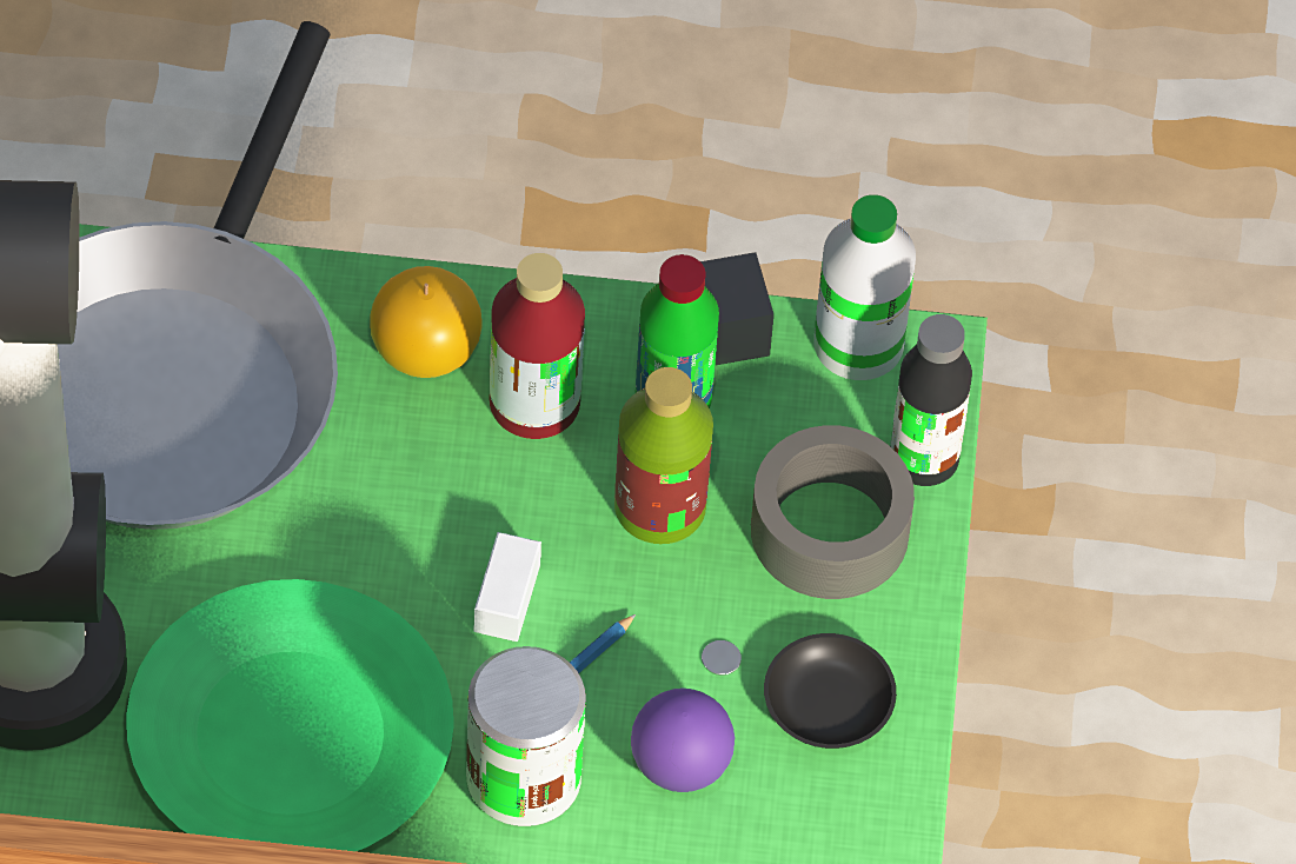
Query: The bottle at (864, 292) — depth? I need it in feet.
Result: 13
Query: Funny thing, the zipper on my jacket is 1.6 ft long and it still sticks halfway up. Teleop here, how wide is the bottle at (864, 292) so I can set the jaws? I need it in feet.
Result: 0.2
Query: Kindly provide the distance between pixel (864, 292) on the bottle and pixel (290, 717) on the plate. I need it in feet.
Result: 1.5
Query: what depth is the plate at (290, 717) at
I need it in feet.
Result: 12.8
